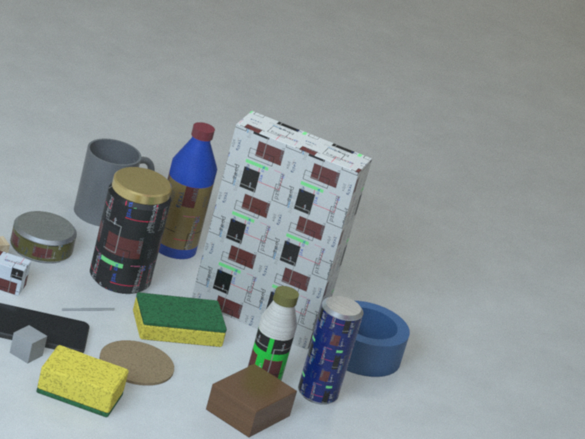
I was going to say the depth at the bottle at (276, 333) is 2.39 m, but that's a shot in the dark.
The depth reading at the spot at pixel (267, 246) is 2.87 m.
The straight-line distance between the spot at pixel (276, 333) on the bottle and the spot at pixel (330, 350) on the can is 0.07 m.
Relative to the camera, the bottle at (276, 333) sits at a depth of 2.74 m.
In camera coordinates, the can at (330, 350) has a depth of 2.75 m.
